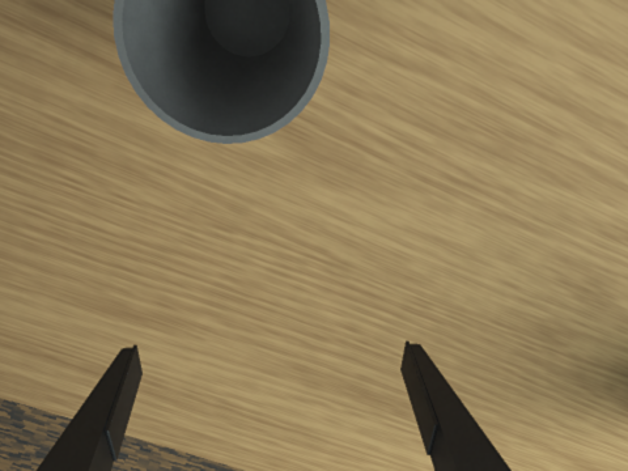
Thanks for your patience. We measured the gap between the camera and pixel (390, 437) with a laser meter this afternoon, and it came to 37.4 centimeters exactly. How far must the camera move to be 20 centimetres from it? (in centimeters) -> That would be 17.4 centimetres.
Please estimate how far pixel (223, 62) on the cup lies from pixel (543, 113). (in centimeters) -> I get 16.3 centimetres.
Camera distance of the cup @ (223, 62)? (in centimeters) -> Depth: 21.1 centimetres.
